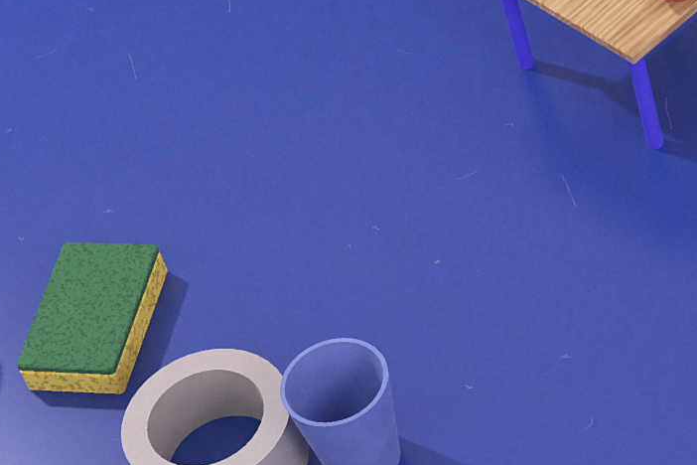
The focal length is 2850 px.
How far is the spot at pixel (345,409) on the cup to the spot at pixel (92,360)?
0.18 m
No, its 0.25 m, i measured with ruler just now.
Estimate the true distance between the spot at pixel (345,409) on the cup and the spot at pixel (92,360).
0.25 m
